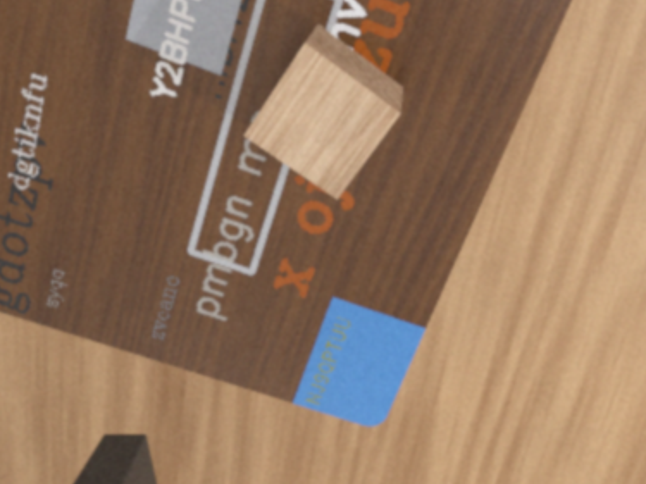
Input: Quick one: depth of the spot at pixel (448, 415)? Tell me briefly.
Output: Roughly 39.5 centimetres.
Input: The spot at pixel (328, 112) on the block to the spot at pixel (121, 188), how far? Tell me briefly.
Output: Roughly 11 centimetres in a straight line.
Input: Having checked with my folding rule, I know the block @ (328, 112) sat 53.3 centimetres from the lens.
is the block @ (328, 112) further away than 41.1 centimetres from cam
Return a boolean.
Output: True
